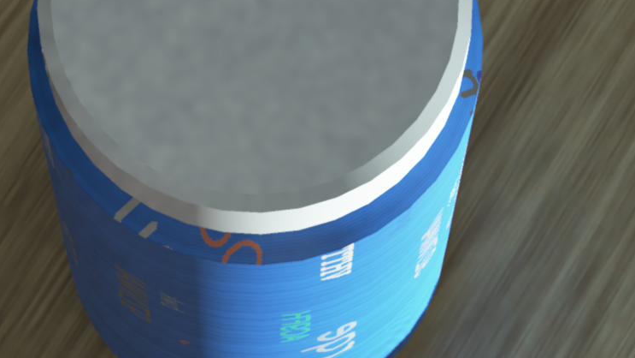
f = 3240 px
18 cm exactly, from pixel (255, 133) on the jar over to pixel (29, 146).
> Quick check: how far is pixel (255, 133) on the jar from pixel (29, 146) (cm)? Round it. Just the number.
18
